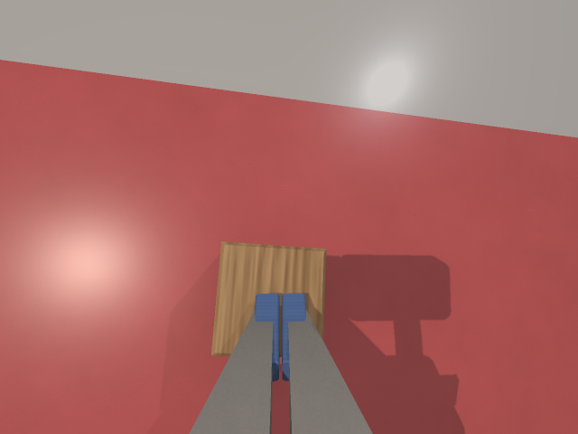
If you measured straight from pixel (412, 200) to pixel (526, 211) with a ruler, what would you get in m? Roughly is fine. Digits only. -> 0.08
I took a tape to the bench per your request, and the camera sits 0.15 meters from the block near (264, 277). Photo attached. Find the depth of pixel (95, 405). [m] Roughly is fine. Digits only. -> 0.17
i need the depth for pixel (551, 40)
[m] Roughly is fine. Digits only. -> 0.26
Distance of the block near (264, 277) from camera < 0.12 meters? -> Nope.
